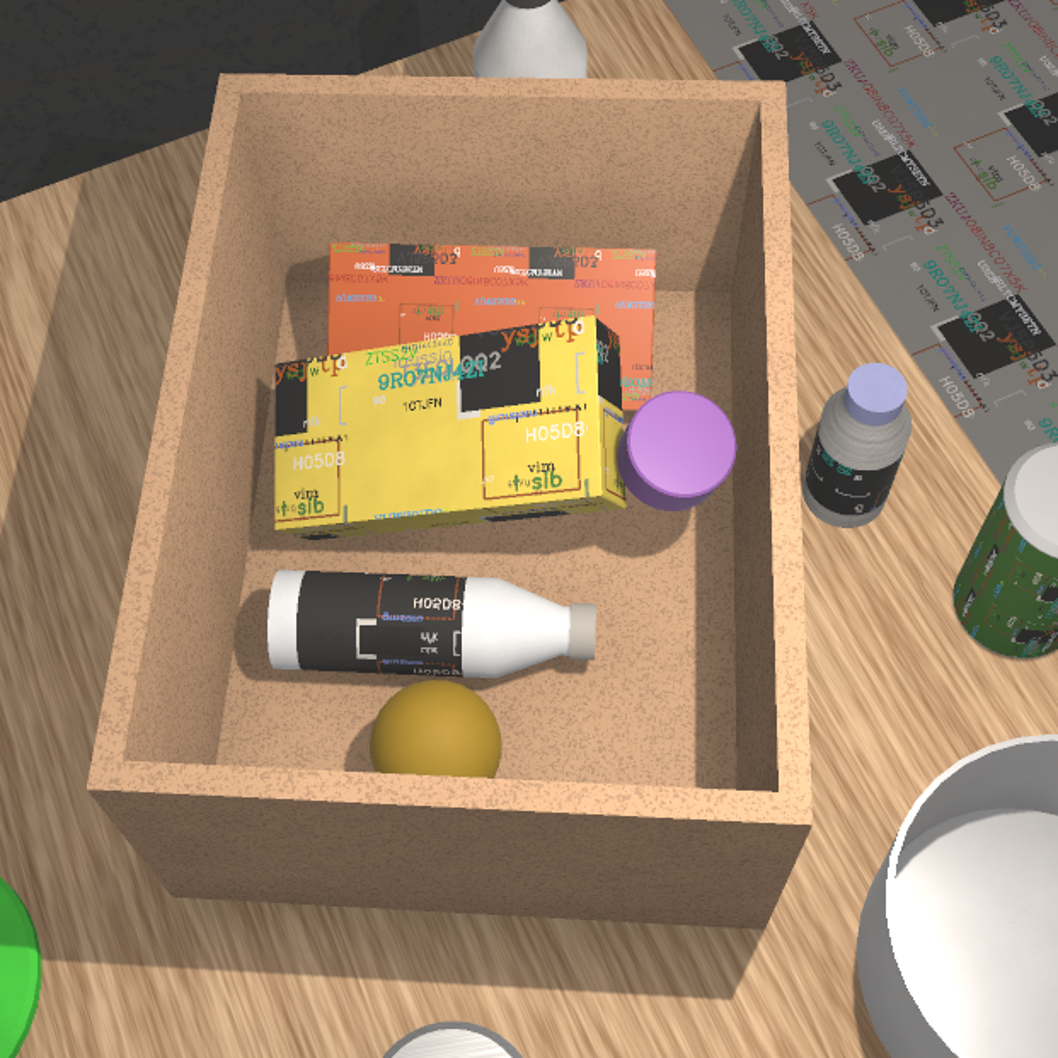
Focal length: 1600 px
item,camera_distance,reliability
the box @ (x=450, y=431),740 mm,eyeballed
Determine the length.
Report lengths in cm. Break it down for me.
Depth ≈ 84.9 cm
Edges: (275, 445), (621, 411)
Size in pixels = √((621 − 275)² + (445 − 411)²) = 348 px
True size = depth × size in pixels ÷ focal length = 84.9 × 348 ÷ 1600 = 18.5 cm
